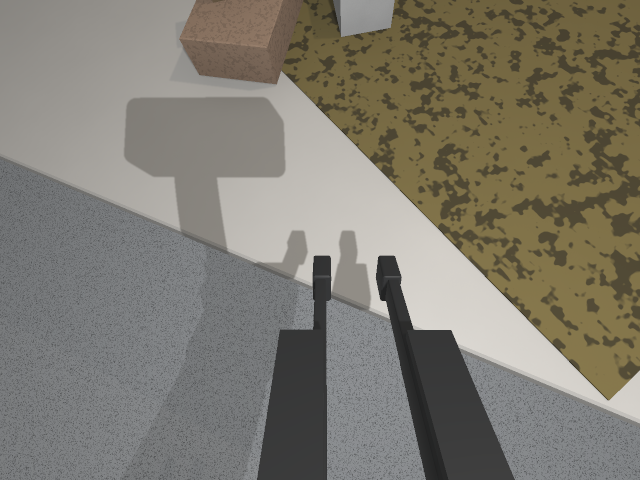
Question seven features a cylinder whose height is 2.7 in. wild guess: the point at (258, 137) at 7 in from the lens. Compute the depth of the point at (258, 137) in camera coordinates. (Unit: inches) That's 10.2 in.
